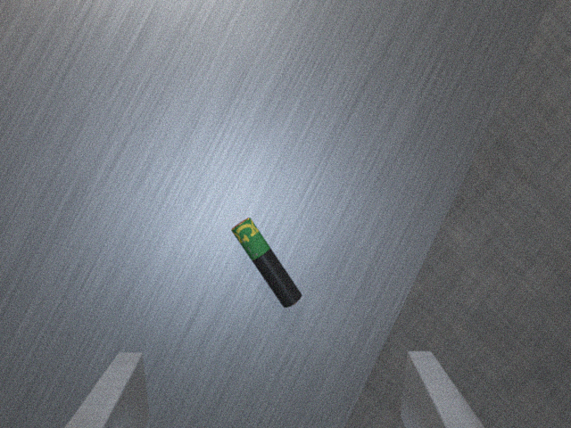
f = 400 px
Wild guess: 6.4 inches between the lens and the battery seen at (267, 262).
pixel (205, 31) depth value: 7.2 inches
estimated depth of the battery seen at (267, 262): 7.1 inches
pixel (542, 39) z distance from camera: 8.3 inches
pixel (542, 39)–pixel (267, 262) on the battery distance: 7.2 inches
